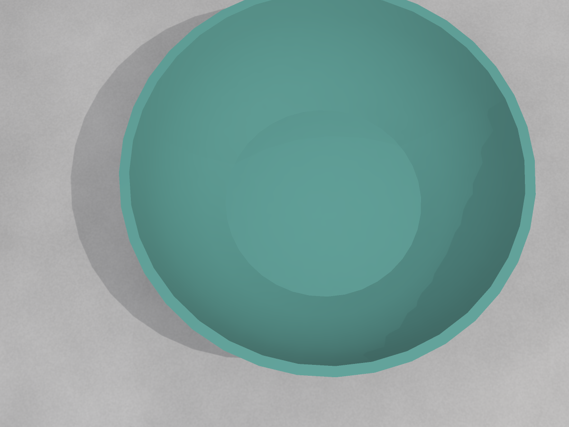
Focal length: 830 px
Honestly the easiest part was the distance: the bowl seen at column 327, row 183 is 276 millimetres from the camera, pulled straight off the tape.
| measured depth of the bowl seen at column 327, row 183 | 276 millimetres |
